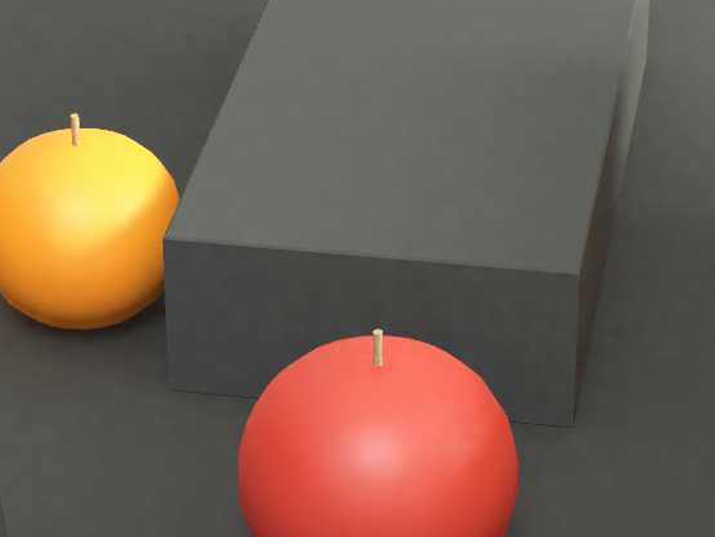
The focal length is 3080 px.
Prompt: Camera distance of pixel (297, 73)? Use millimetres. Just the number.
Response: 1011

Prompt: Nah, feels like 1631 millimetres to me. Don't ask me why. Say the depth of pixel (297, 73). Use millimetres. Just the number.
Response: 1011

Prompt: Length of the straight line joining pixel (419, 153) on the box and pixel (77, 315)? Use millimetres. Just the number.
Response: 118

